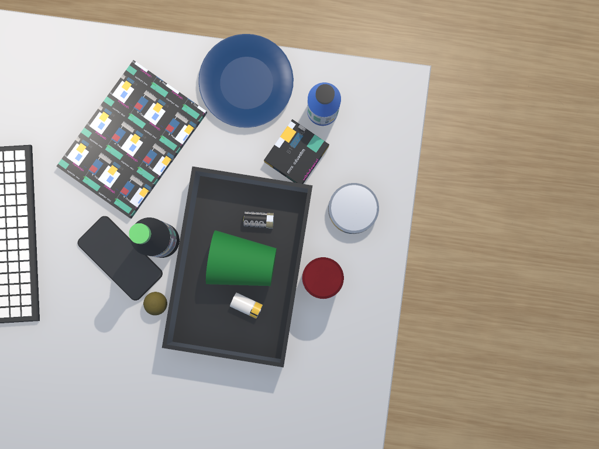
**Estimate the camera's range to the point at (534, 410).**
~2.17m

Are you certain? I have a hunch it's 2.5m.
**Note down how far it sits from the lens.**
~2.17m

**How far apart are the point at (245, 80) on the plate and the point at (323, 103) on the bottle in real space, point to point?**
~0.2m

